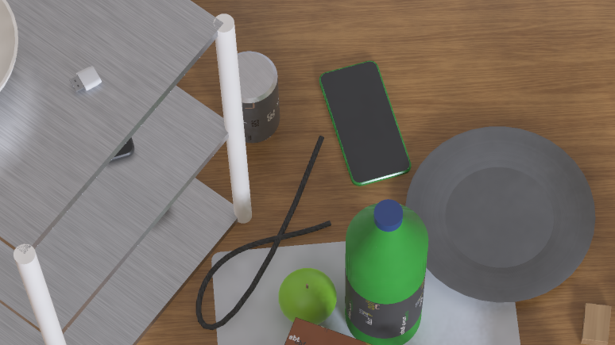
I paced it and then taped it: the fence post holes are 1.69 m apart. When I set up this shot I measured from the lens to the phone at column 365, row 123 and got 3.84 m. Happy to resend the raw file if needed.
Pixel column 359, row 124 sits 3.84 m from the camera.
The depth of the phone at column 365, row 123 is 3.84 m.
